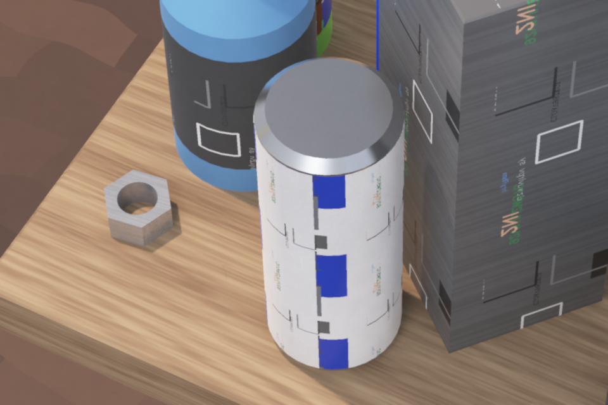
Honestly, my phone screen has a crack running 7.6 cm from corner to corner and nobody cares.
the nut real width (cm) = 2.5
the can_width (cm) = 5.2
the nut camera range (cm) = 97.3
